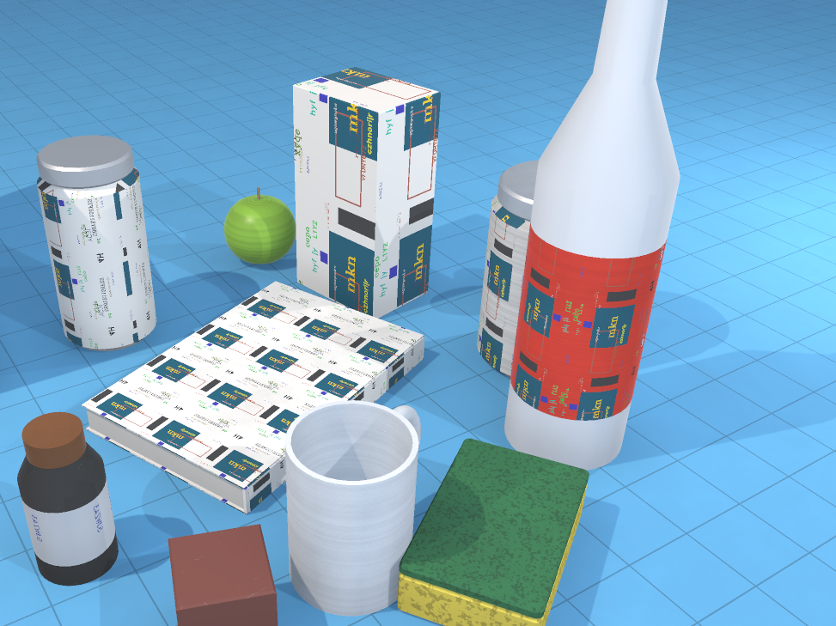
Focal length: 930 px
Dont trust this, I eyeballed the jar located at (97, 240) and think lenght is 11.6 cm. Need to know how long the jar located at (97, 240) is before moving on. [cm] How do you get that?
Depth ≈ 66.7 cm
Edges: (81, 135), (112, 349)
Apparent size = sqrt((112 - 81)^2 + (349 - 135)^2) = 216 px
Actual size = depth * apparent size / focal length = 66.7 * 216 / 930 = 15.5 cm
